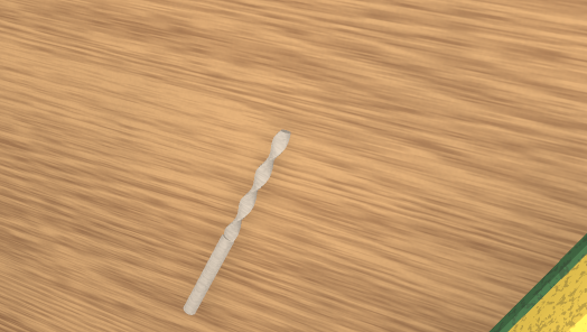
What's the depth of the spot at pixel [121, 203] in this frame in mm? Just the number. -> 144
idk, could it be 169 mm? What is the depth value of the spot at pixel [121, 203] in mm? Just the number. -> 144
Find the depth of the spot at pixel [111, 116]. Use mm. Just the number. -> 139
